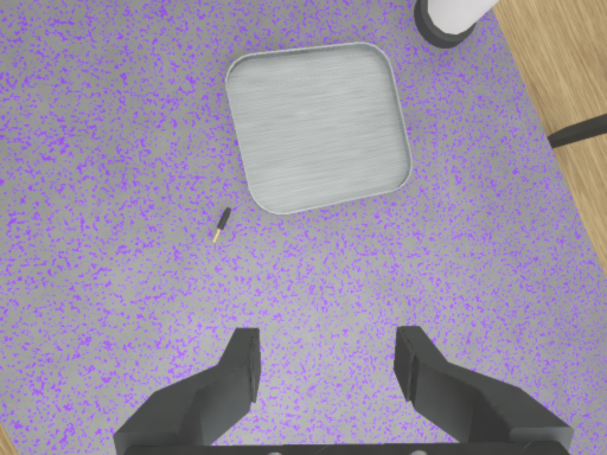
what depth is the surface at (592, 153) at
1.571 m
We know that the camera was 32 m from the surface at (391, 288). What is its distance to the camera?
It looks closer to 0.422 m, so I'd double-check that 32 m.
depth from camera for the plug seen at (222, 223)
0.372 m
